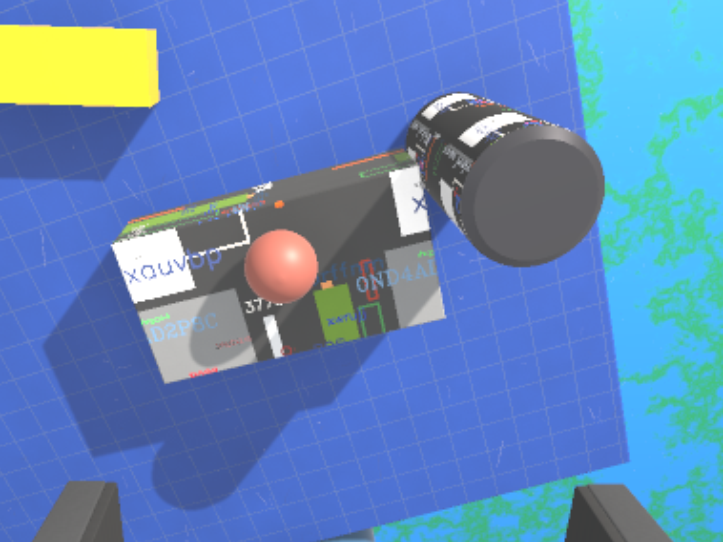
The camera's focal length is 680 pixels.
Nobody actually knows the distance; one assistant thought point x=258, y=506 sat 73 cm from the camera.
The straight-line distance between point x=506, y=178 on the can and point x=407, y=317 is 12 cm.
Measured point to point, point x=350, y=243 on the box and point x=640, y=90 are 102 cm apart.
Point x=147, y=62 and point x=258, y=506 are 30 cm apart.
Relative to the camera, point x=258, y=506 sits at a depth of 45 cm.
